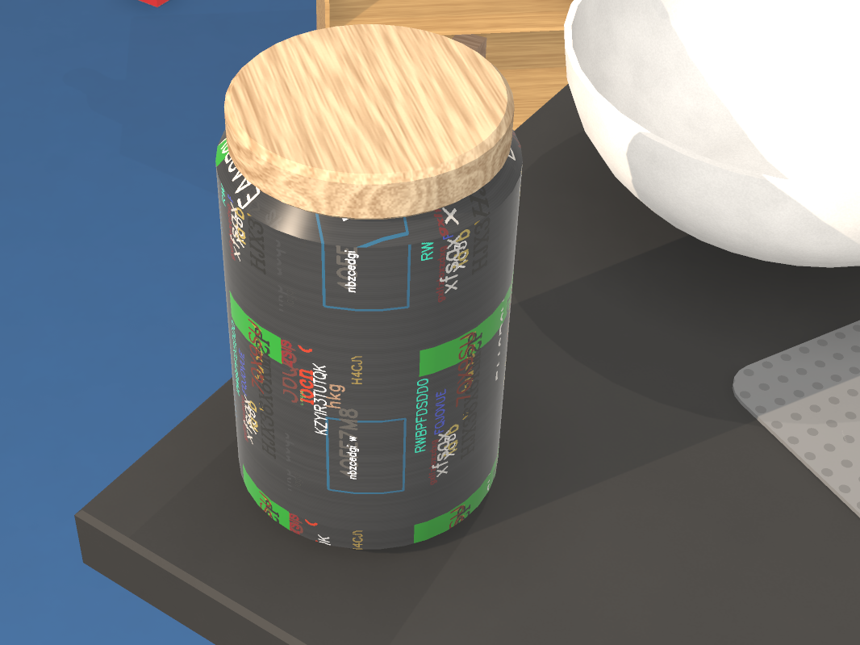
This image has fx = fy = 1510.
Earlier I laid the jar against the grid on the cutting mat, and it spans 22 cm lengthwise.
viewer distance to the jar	55 cm
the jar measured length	22 cm
